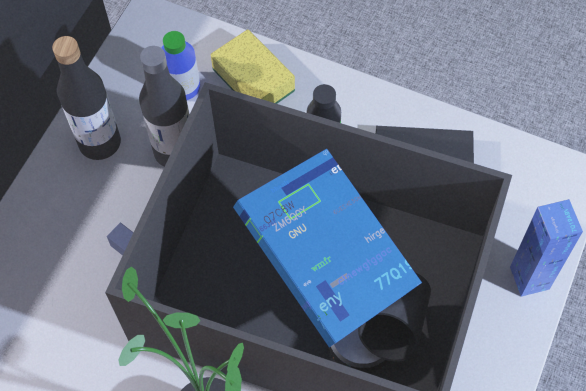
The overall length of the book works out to 19.7 centimetres.
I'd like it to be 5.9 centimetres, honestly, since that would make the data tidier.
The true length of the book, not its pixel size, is 19.7 centimetres.
